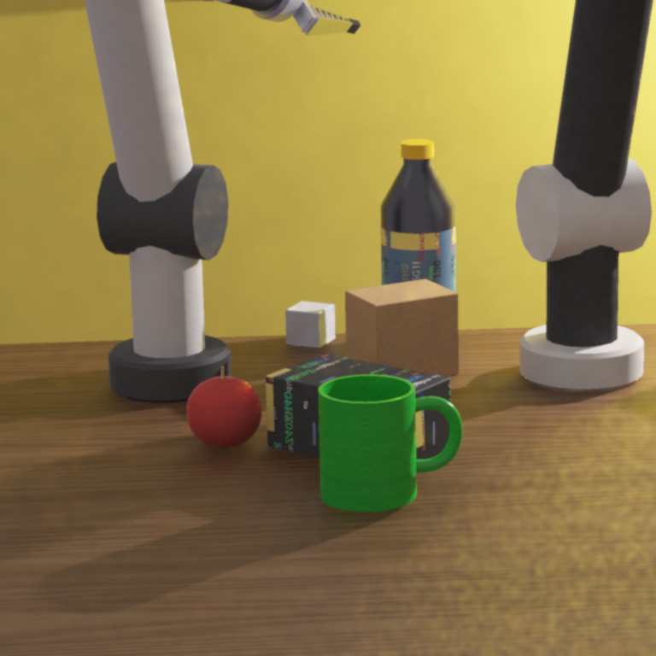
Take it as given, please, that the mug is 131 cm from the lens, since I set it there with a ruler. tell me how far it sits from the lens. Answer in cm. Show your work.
Distance from the camera = 131.0 cm (from the question)
Answer: 131.0 cm
